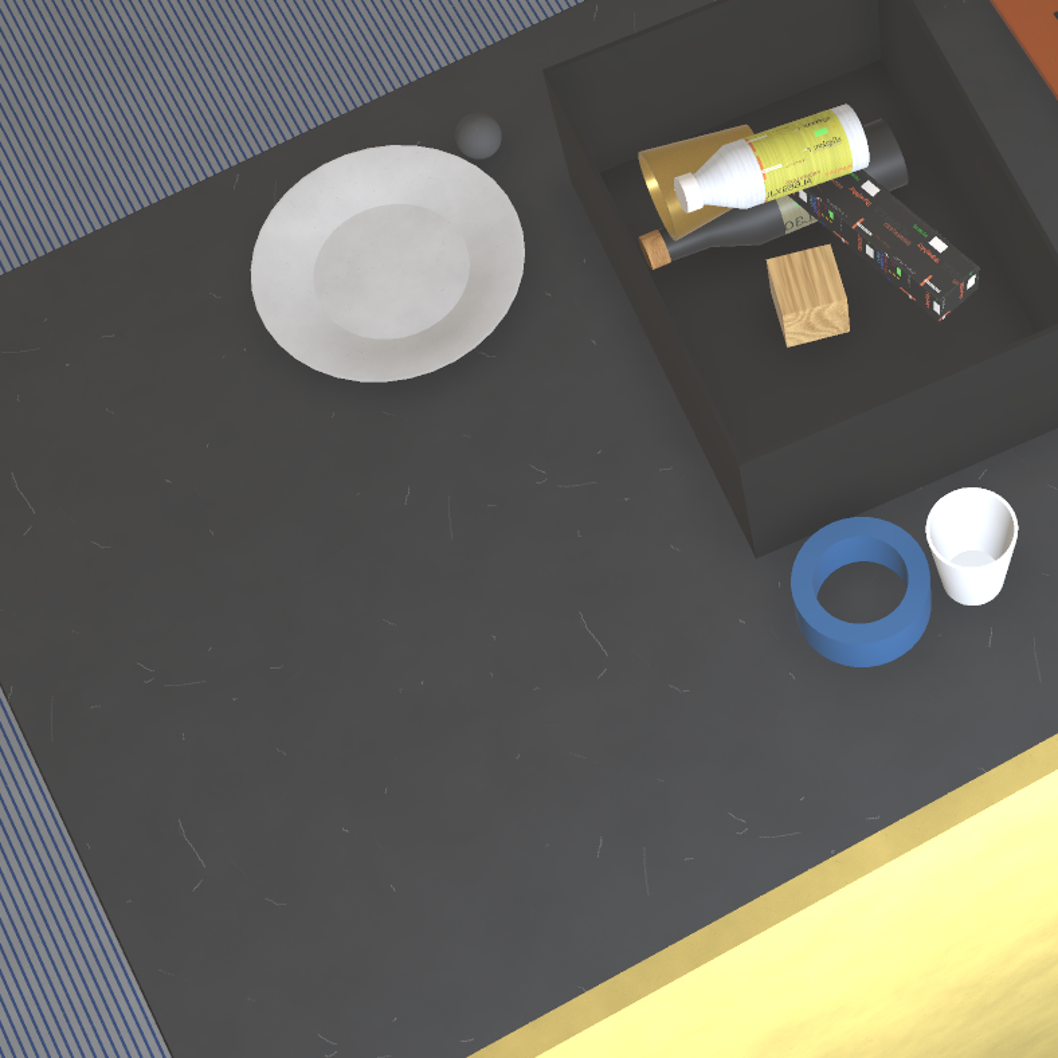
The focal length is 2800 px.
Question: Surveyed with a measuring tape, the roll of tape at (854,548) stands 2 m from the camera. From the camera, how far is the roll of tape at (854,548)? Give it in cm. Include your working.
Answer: Distance: about 200.0 cm (as stated)
So the depth is 200.0 cm.
